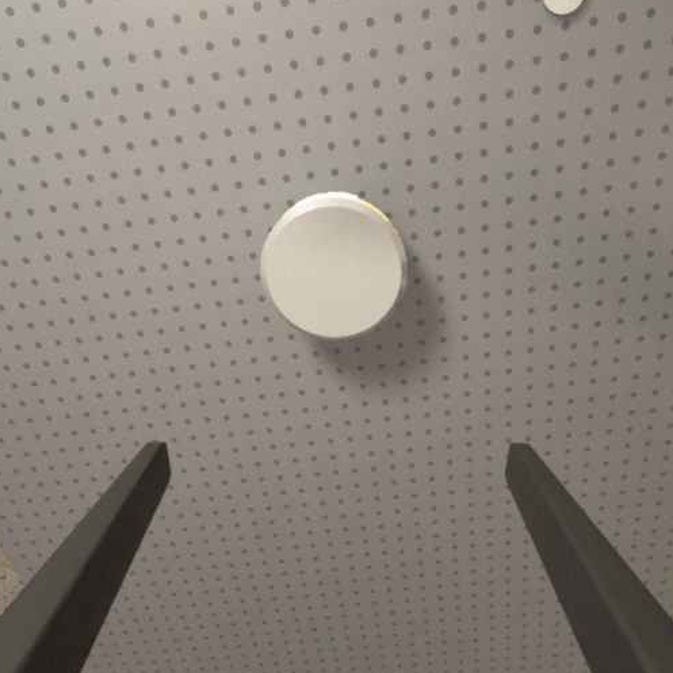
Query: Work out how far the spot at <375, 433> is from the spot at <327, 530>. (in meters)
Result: 0.102m.
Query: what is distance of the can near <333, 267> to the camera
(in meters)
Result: 0.259m.
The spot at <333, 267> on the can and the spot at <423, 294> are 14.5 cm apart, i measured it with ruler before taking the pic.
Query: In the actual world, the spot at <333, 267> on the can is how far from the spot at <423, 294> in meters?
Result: 0.145m.
